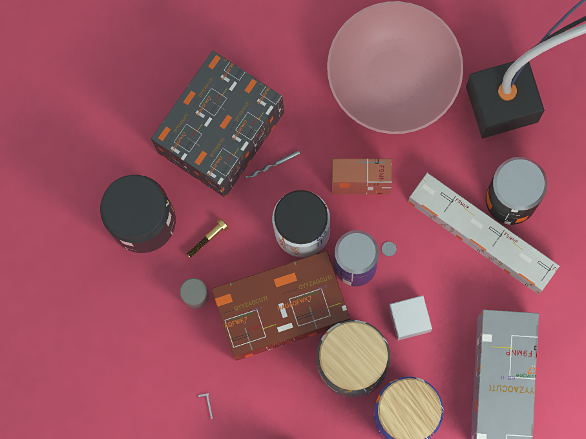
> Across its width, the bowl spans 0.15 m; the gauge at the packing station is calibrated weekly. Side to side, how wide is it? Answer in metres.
0.15 m
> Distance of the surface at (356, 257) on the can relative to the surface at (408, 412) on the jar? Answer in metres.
0.17 m
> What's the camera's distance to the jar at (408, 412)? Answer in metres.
1.92 m
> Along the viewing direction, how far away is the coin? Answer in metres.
2.05 m
